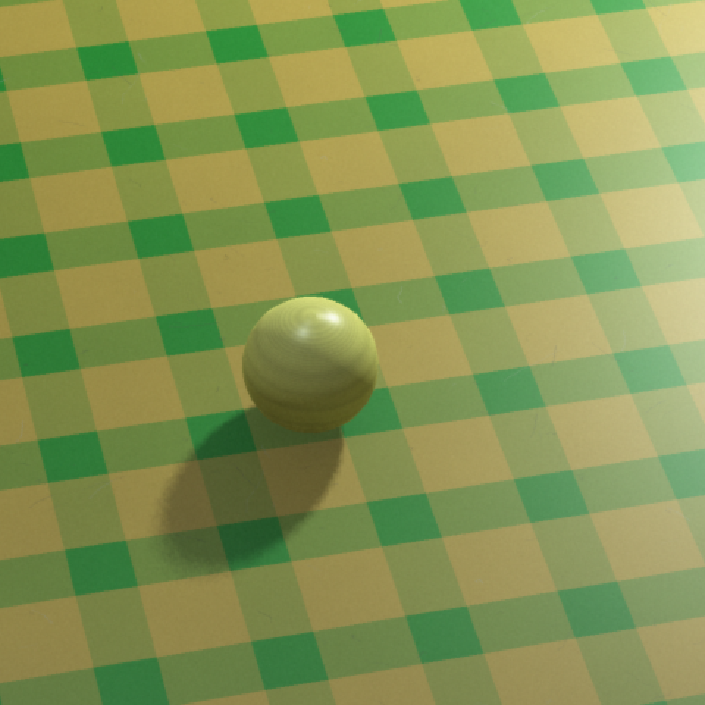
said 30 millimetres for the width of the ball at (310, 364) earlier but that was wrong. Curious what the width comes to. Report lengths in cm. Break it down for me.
Distance ≈ 90.9 cm
Edge pixels: (243, 364), (378, 364)
Size in pixels = 378 − 243 = 135 px
Focal length ≈ 3150 px
Real size = distance × size in pixels / focal length = 90.9 × 135 / 3150 = 3.9 cm
